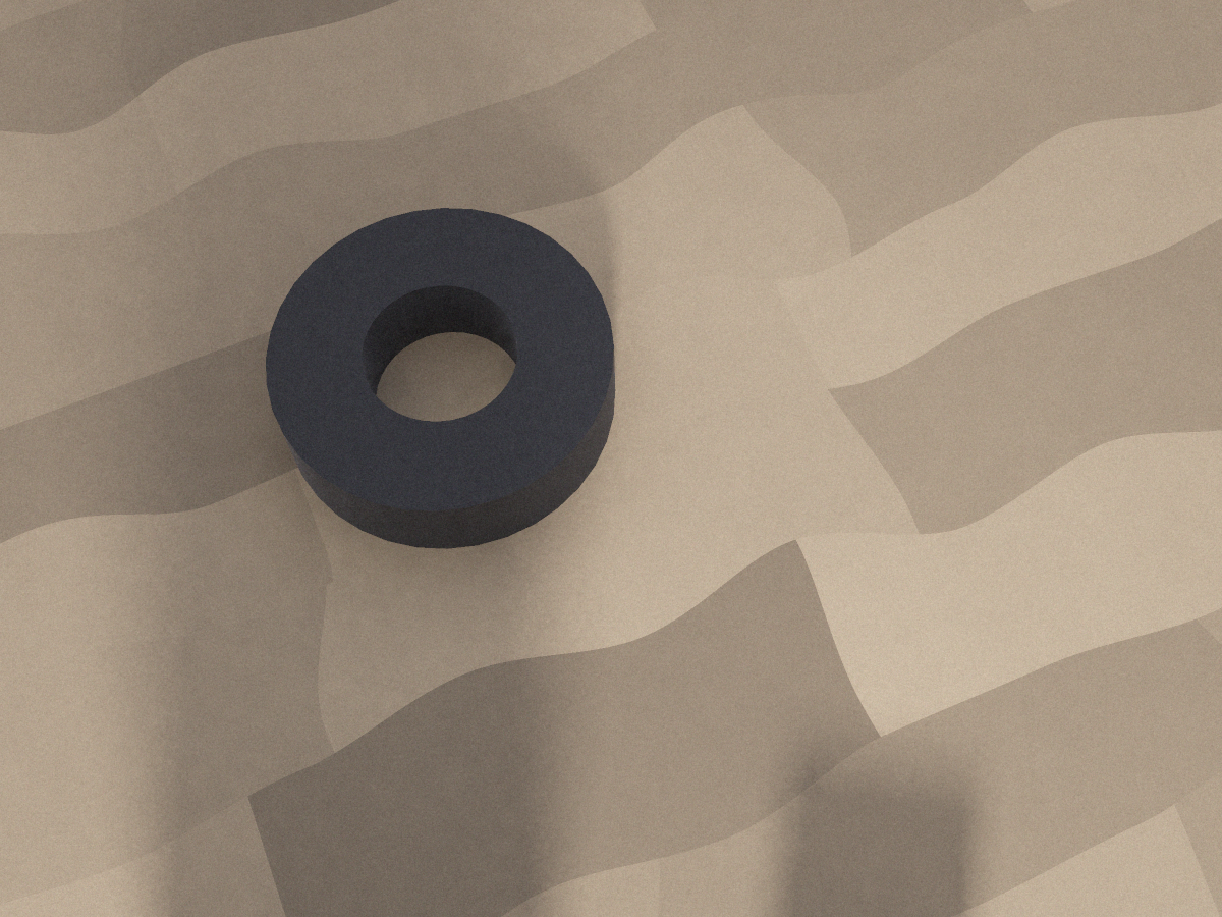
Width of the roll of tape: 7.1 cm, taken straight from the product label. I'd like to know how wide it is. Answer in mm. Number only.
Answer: 71
